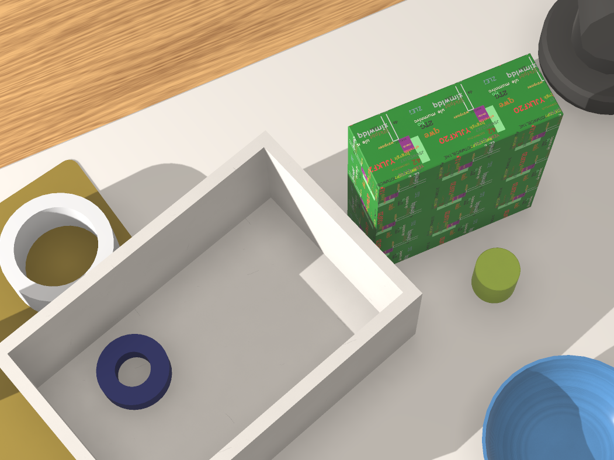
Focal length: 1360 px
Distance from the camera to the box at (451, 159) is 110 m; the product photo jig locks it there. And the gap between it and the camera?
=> 110 m can't be right. It looks like about 107.4 cm.
